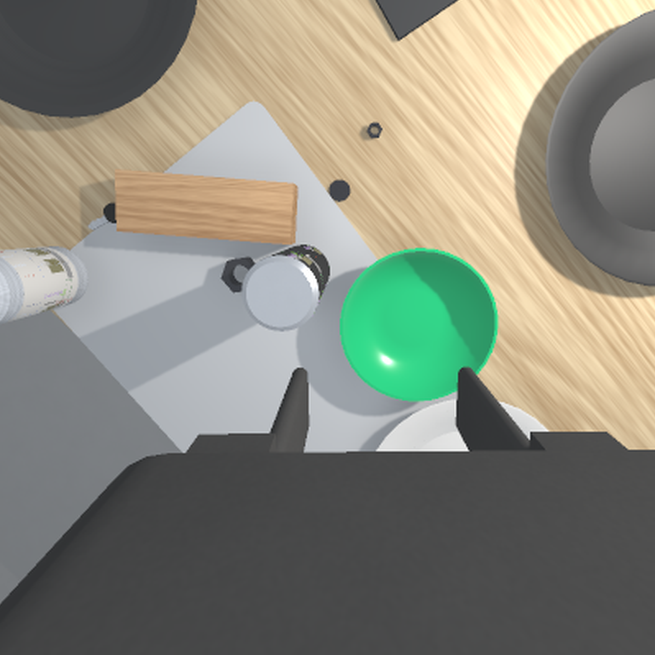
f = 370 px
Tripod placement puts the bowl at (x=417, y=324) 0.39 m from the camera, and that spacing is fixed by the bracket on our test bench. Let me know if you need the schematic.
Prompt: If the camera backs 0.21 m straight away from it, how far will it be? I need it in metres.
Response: That comes to 0.6 m.

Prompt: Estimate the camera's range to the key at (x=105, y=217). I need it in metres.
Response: The camera is 0.382 m from the key at (x=105, y=217).

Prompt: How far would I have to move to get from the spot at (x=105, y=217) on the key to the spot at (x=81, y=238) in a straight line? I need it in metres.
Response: I get 0.038 m.

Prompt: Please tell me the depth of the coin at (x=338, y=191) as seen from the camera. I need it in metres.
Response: The depth is 0.361 m.

